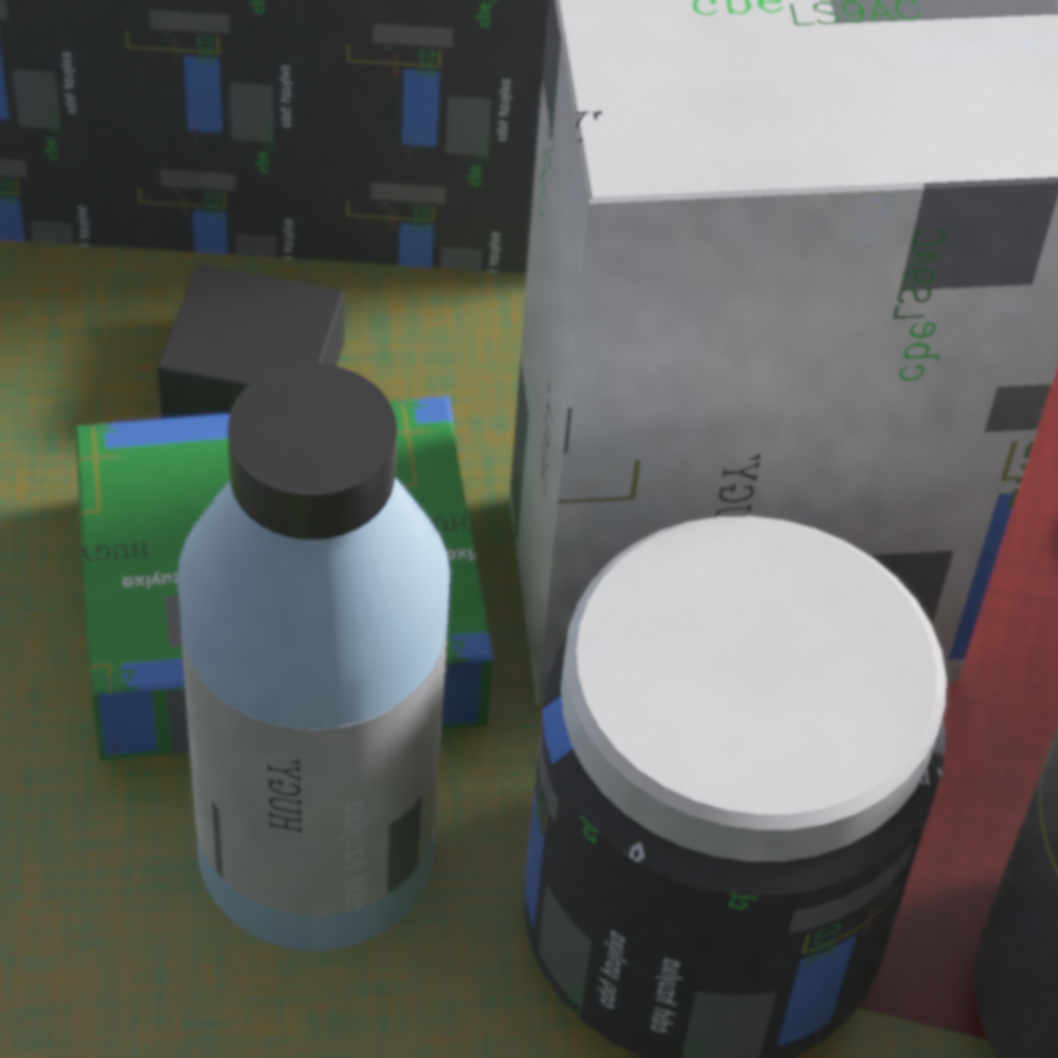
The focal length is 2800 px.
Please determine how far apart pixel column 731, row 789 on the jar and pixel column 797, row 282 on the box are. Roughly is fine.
10 cm.
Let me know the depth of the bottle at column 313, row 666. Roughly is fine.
51 cm.
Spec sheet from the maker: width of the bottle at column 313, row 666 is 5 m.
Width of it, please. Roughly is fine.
Roughly 5 cm. The 5 m figure must have the wrong number or unit.
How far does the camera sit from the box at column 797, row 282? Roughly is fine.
52 cm.
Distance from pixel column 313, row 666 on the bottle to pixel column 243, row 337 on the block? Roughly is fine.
17 cm.
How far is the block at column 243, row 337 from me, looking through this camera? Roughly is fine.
67 cm.
